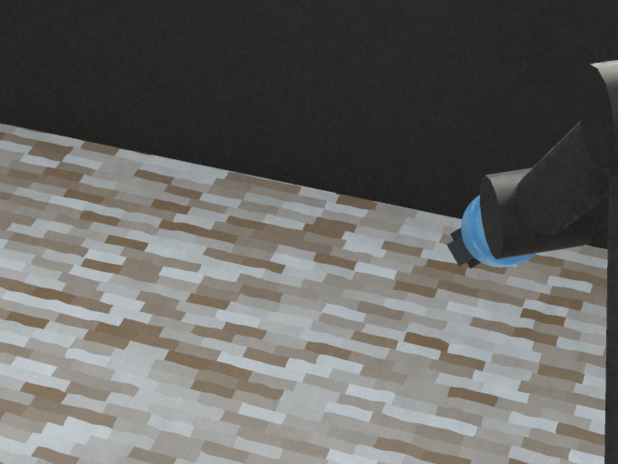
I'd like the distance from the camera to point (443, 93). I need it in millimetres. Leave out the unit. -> 1284
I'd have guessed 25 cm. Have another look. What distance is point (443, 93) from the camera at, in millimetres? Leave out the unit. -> 1284
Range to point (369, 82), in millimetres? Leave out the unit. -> 1306
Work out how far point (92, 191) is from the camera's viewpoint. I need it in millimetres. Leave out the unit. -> 1435
